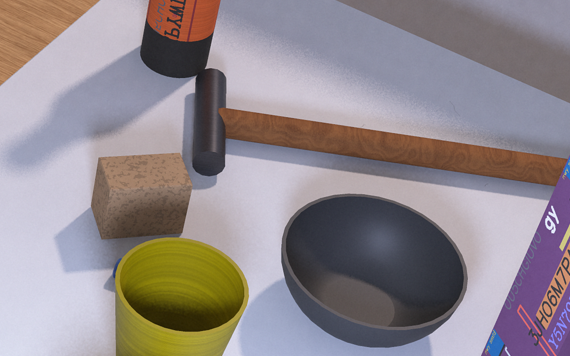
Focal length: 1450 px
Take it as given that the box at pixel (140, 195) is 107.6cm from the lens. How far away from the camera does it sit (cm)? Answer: 107.6
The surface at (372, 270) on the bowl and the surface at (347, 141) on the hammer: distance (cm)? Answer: 13.7
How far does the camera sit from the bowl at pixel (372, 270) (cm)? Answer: 112.3
